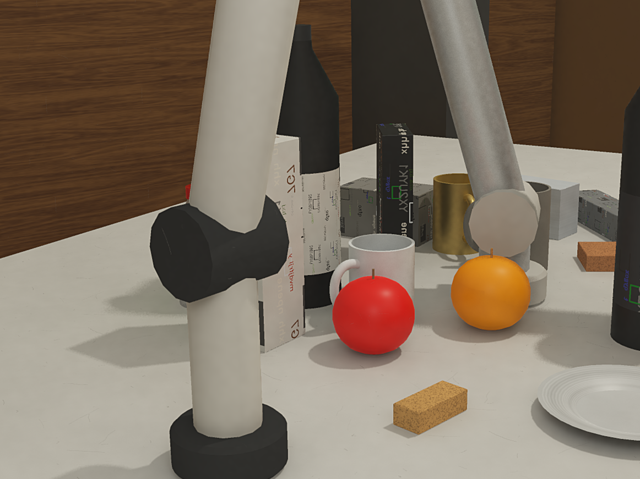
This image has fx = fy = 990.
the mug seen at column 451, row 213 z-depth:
51.1 inches
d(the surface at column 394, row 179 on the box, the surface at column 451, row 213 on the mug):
4.7 inches
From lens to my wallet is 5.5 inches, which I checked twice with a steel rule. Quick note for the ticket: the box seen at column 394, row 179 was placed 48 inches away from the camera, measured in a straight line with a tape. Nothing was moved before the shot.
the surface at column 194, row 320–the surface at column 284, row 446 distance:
4.8 inches
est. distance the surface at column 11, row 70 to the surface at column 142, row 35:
20.6 inches
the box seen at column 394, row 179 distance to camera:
48 inches
